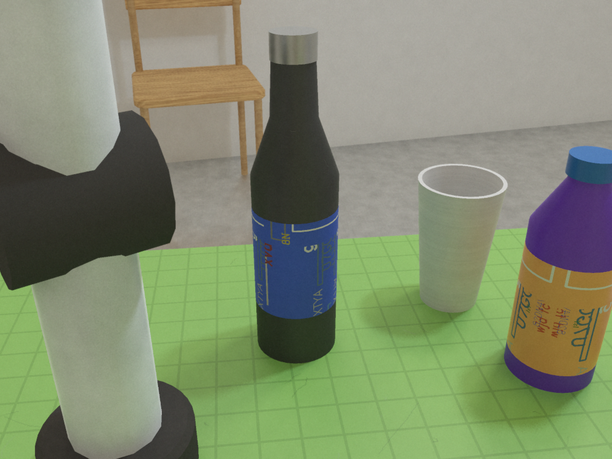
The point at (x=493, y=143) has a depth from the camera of 2.981 meters.
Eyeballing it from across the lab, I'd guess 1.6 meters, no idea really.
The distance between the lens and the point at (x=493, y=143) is 2.981 meters.
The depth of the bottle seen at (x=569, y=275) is 0.39 meters.
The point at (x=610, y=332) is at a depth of 0.492 meters.
